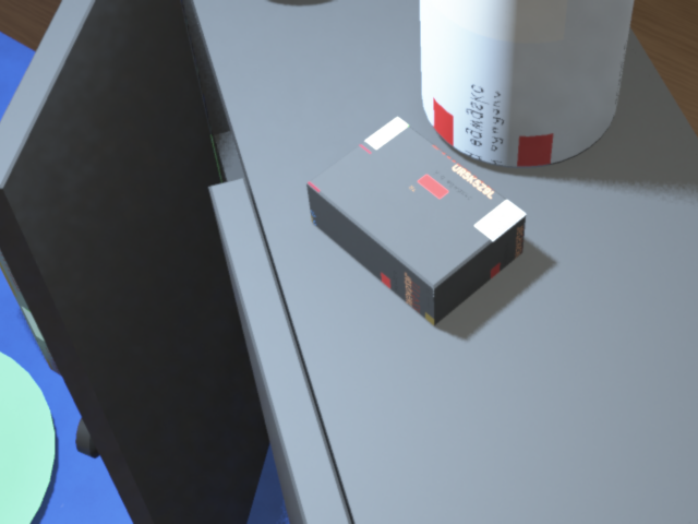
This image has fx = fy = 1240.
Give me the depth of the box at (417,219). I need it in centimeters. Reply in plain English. In camera coordinates, the box at (417,219) has a depth of 41.7 cm.
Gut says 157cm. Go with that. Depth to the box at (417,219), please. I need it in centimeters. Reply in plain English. The range from the camera to the box at (417,219) is 41.7 cm.
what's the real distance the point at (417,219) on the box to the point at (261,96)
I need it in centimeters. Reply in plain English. Between the point at (417,219) on the box and the point at (261,96), the distance is 10.4 cm.
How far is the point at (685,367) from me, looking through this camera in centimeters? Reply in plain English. The scene depth at the point at (685,367) is 40.3 cm.
